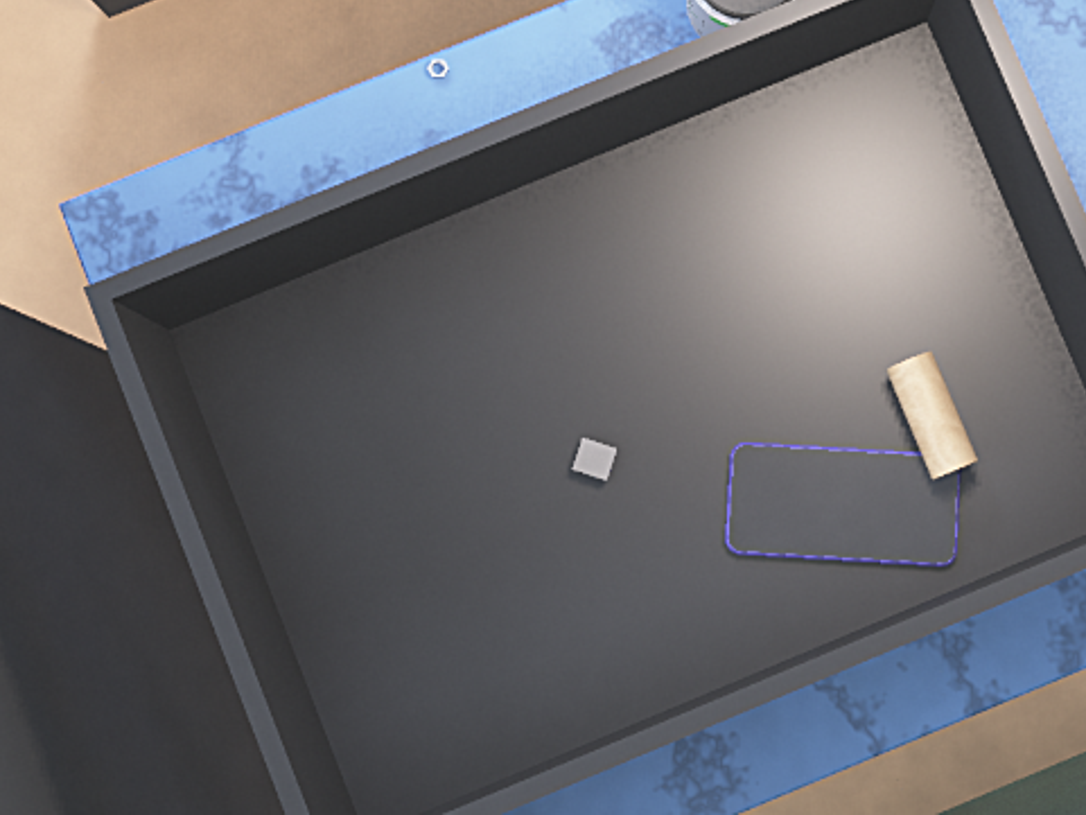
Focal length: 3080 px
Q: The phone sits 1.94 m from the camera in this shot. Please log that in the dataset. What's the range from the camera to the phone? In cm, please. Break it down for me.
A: Depth = 194.0 cm (given)
So the depth is 194.0 cm.
